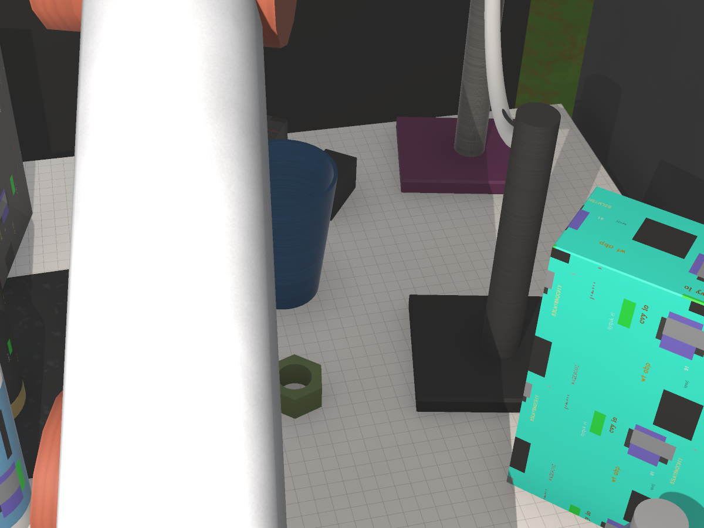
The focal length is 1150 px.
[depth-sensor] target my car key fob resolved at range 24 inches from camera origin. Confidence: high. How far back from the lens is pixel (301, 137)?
42 inches

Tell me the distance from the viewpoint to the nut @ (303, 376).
33 inches

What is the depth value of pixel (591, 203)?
26 inches

